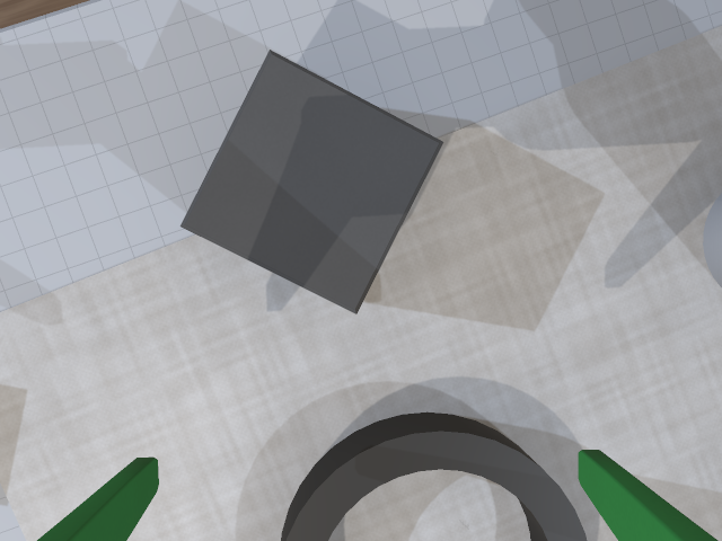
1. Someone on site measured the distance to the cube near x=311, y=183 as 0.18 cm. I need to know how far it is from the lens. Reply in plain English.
It looks closer to 0.179 meters, so I'd double-check that 0.18 cm.
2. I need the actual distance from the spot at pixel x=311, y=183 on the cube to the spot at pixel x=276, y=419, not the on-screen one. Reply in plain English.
It's about 0.092 meters.
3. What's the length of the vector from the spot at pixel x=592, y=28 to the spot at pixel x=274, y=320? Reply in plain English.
Around 0.148 meters, point to point.
